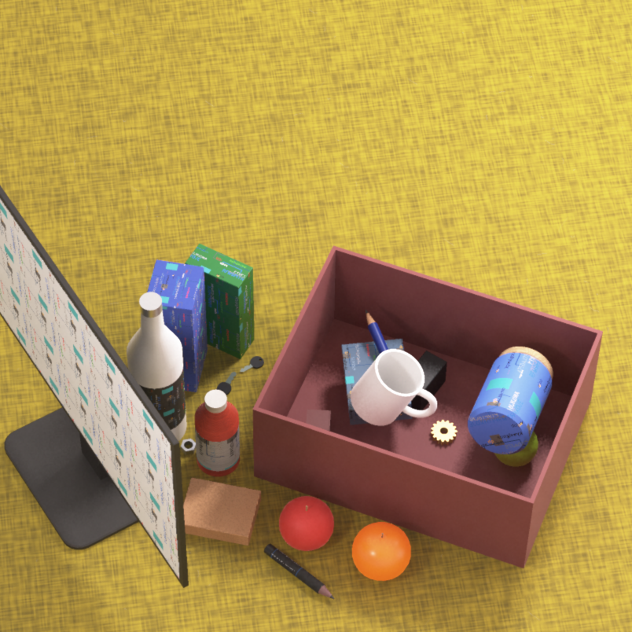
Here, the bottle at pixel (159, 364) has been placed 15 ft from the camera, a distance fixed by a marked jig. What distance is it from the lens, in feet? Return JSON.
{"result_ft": 15}
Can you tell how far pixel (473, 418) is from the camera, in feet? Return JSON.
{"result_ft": 15.1}
